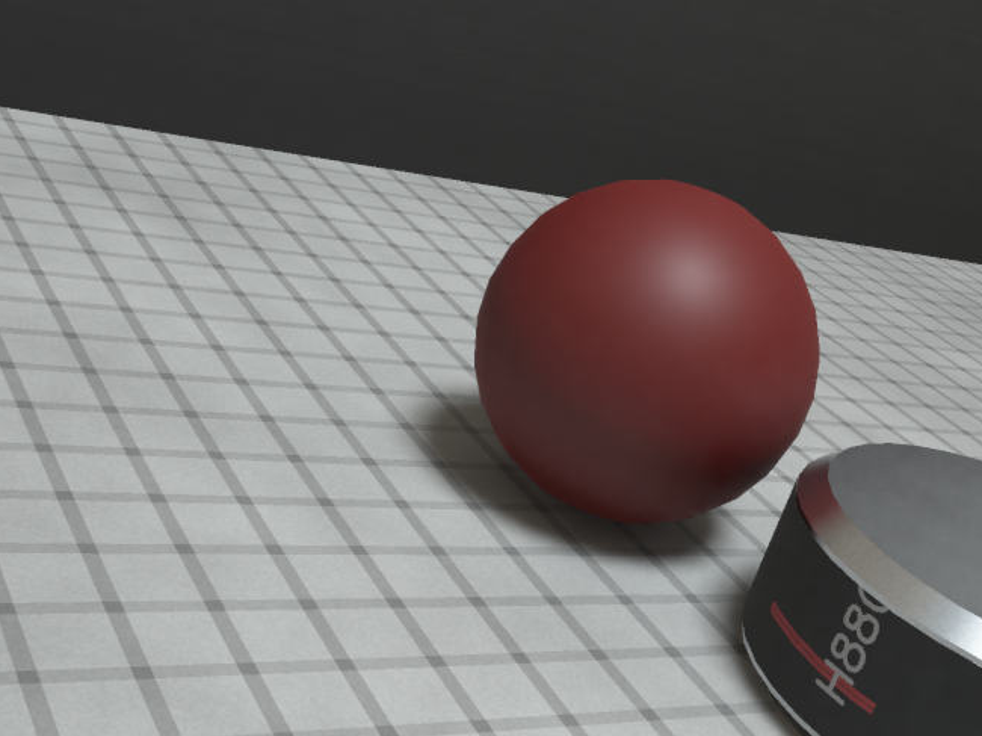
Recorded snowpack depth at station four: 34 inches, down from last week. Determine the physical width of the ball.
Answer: 2.5 inches
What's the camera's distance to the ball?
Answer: 10.1 inches
